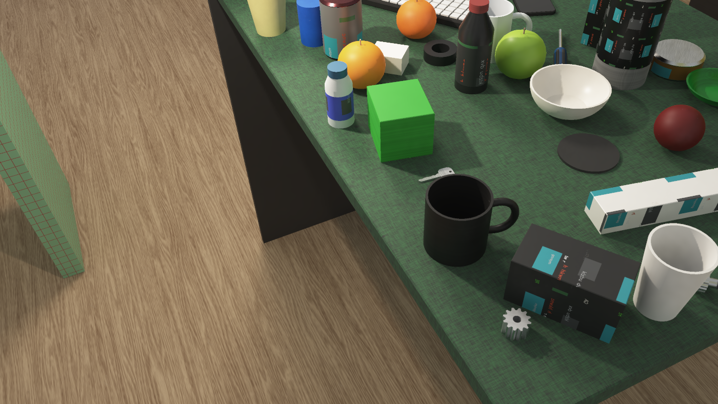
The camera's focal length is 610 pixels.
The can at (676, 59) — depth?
1012 millimeters
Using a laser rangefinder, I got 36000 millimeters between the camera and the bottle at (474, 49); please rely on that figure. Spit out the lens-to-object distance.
36000 millimeters can't be right. It looks like about 967 millimeters.
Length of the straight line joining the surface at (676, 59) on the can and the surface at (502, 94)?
290 millimeters
